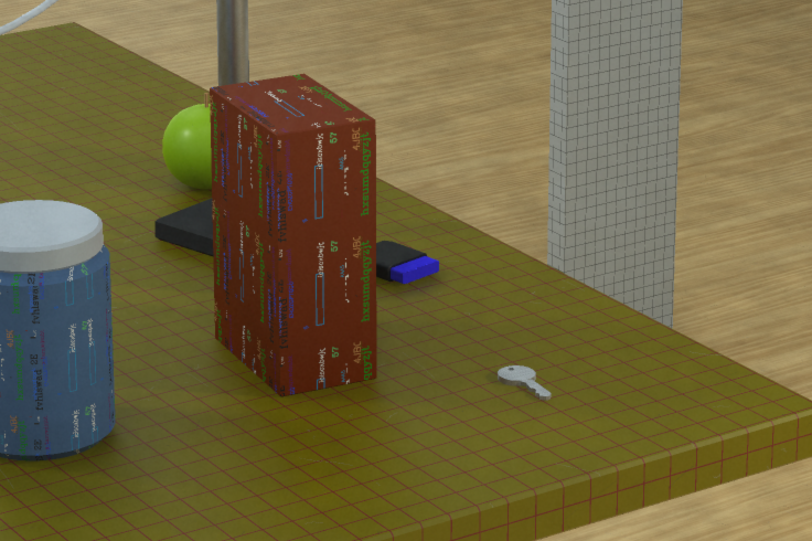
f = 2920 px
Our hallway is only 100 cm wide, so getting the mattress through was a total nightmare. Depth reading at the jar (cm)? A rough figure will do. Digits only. 156
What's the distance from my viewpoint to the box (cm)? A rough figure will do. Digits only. 164
